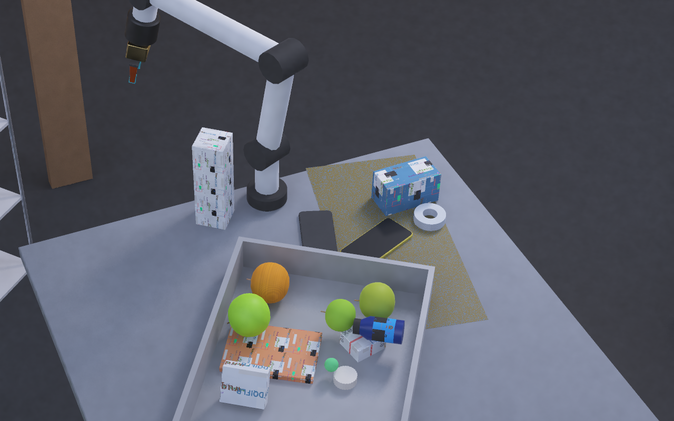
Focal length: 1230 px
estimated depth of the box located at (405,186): 2.63 meters
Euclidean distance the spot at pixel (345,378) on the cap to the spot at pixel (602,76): 2.56 meters
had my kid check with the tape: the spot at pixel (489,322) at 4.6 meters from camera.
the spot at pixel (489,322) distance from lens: 4.6 meters
